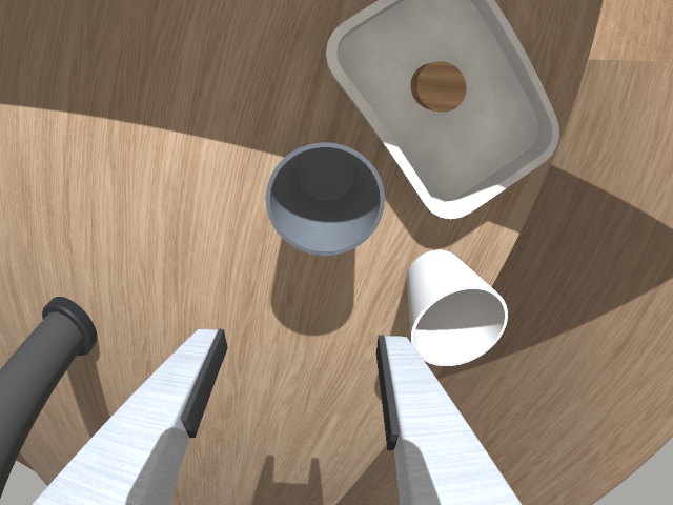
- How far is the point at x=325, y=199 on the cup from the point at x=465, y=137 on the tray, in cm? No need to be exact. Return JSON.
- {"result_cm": 14}
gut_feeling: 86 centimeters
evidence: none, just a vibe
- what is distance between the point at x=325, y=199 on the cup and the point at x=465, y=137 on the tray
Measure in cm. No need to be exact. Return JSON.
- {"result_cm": 14}
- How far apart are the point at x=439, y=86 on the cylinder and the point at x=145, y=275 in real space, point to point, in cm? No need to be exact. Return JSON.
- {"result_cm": 34}
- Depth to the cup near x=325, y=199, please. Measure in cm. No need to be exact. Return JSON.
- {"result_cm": 30}
